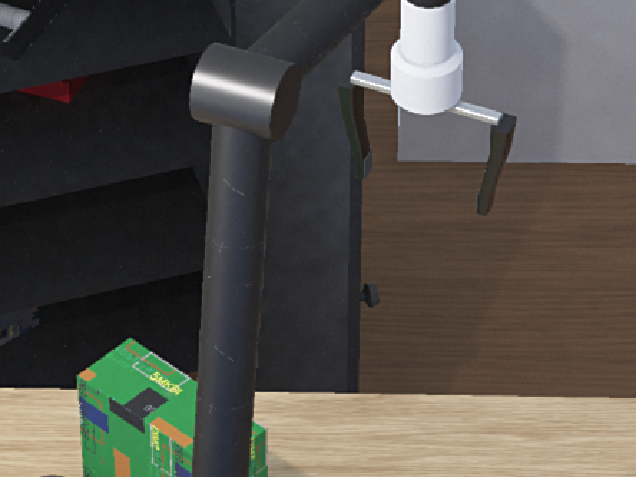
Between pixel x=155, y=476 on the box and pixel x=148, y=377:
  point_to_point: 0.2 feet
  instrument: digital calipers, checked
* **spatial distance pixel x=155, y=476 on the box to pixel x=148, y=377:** 0.2 feet.
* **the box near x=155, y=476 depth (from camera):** 6.2 feet.
